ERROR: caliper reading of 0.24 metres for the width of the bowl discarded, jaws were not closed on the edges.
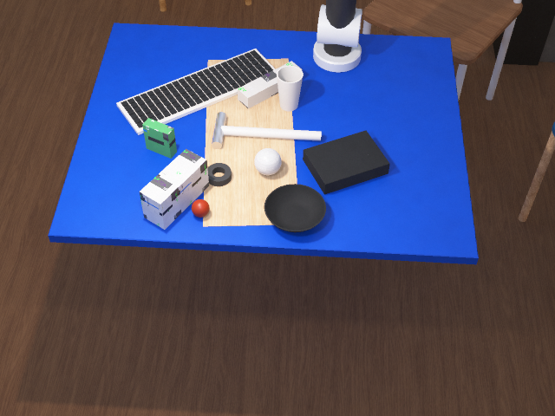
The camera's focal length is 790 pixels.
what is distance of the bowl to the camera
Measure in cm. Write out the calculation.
Real size ≈ 14.3 cm
Edges: (264, 208), (325, 208)
Size in pixels = 325 - 264 = 61 px
Depth = focal length * real size / size in pixels = 790 * 14.3 / 61 = 185.2 cm
